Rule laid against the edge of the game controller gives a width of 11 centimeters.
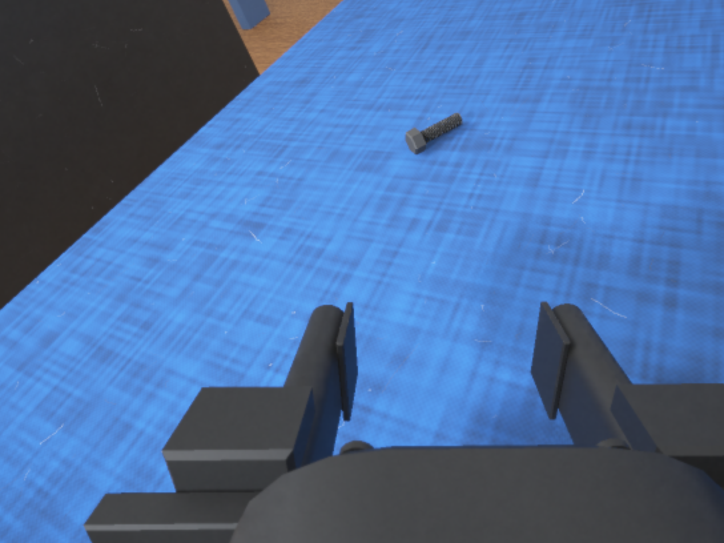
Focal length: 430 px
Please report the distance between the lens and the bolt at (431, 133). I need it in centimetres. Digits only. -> 24.5
